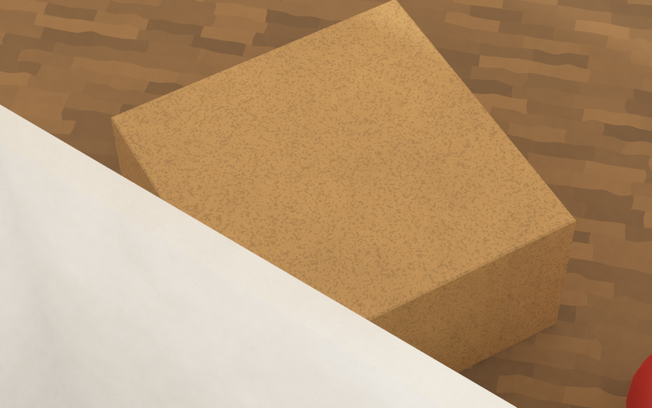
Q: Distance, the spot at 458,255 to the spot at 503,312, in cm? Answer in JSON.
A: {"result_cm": 5.1}
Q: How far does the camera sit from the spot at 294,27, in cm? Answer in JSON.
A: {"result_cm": 81.9}
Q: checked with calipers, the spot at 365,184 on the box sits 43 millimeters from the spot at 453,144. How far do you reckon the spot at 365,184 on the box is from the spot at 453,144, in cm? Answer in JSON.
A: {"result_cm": 4.3}
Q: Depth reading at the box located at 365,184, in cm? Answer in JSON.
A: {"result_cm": 65.9}
